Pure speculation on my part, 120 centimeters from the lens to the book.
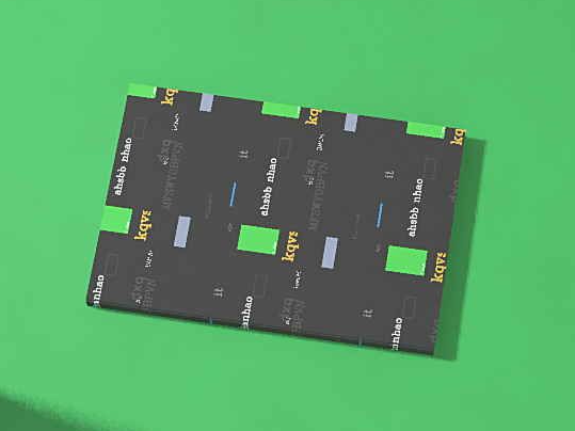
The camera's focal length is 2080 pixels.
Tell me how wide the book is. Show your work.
Distance from the camera ≈ 118.3 cm
Endpoints: (259, 329), (291, 105)
Size in the image = √((291 − 259)² + (329 − 105)²) = 226 px
Physical size = distance from the camera × size in the image / focal length = 118.3 × 226 / 2080 = 12.9 cm
